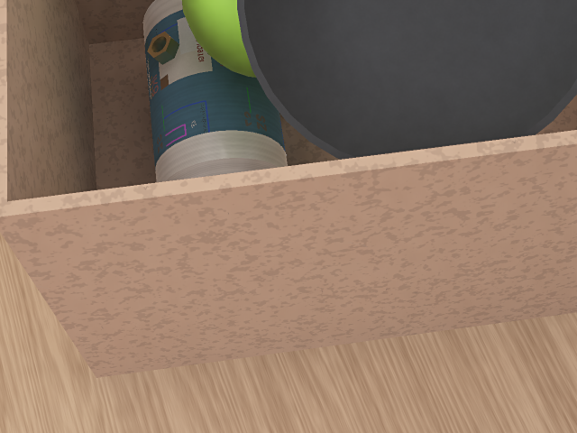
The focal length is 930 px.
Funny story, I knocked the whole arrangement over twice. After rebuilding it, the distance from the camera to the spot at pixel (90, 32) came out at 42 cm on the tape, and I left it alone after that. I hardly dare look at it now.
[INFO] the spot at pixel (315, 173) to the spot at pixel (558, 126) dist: 20 cm
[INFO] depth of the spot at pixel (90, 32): 42 cm
